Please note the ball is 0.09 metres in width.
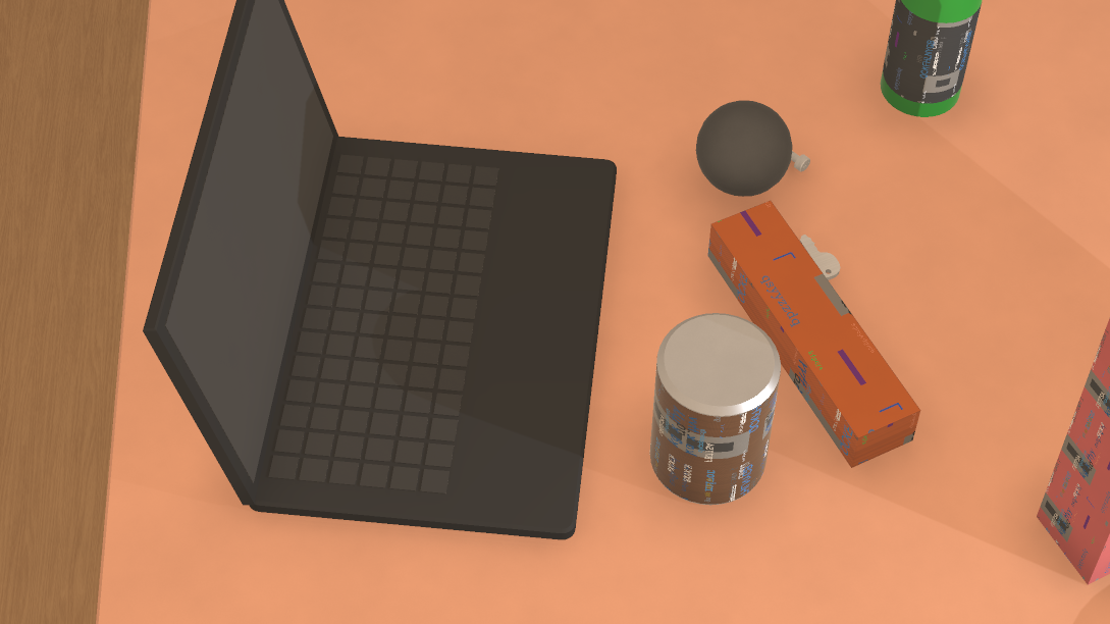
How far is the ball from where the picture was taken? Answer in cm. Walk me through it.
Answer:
Physical size = 9.0 cm (from the question)
Endpoints: (701, 127), (786, 169)
Size in the image = sqrt((786 - 701)^2 + (169 - 127)^2) = 95 px
Focal length: about 2070 px
Distance = focal length * physical size / size in the image = 2070 * 9.0 / 95 = 196.1 cm
